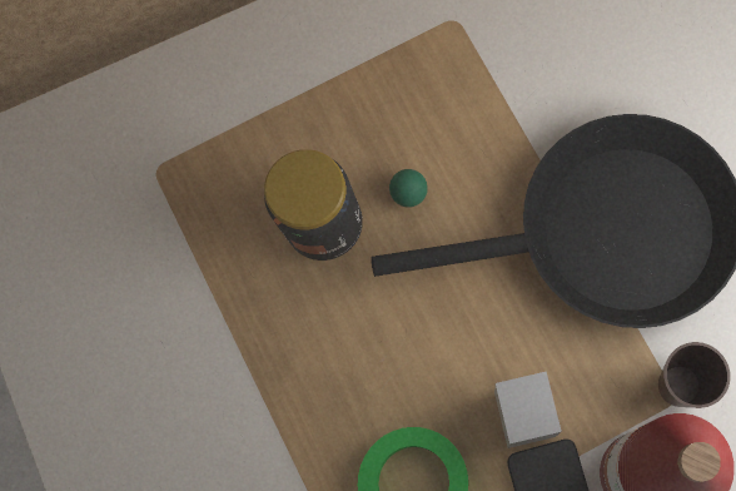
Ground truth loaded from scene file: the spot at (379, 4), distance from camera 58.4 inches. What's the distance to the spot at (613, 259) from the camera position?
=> 53.3 inches.
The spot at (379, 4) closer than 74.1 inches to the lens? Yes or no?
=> Yes.
